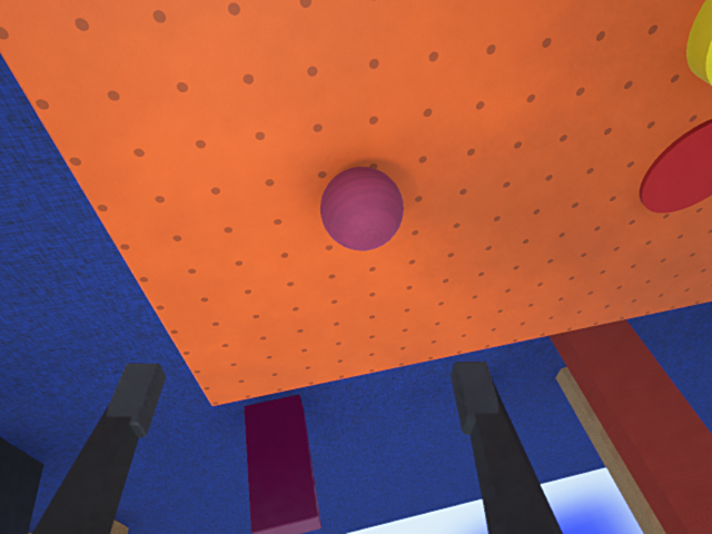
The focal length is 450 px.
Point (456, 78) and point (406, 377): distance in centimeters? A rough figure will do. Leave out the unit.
194
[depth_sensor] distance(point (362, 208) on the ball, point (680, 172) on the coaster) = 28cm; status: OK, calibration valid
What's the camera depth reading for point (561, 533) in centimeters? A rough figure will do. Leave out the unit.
176
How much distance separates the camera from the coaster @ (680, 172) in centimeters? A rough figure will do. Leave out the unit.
37
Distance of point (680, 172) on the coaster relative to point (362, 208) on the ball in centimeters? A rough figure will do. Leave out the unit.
28
